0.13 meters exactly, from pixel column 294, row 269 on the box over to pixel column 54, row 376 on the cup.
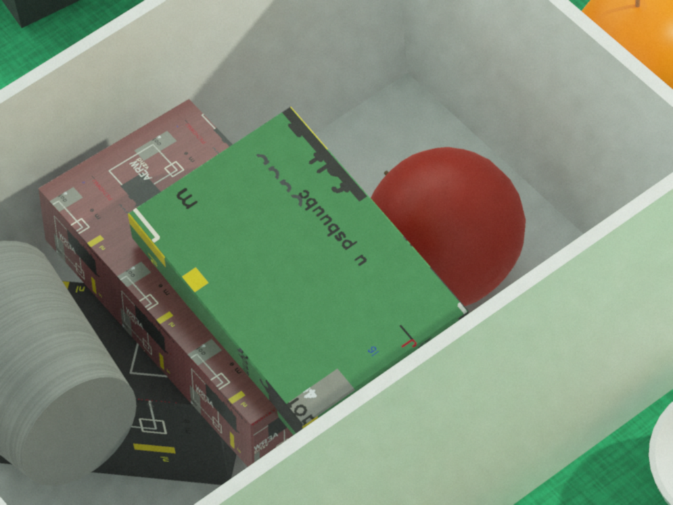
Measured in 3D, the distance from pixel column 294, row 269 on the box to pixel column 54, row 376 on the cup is 0.13 meters.
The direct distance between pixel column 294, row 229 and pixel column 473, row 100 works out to 0.22 meters.
